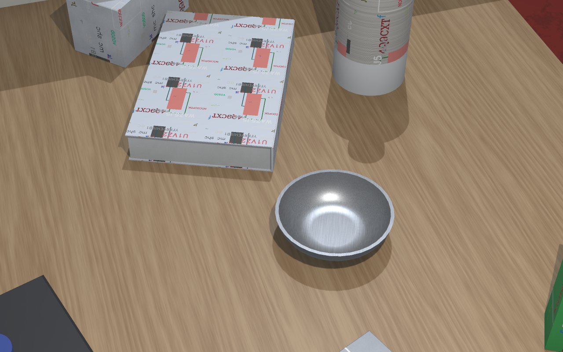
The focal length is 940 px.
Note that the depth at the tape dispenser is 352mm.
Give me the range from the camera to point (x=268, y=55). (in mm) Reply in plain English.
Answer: About 959mm.
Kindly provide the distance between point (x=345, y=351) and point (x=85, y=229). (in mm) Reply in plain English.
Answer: They're about 267mm apart.
